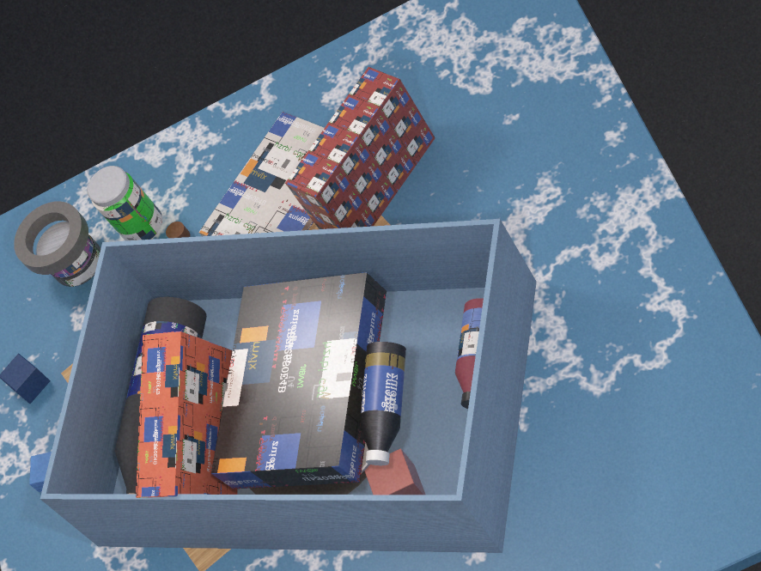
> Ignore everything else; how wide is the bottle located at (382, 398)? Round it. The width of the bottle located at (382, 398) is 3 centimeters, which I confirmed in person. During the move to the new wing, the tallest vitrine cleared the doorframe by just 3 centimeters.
3 centimeters
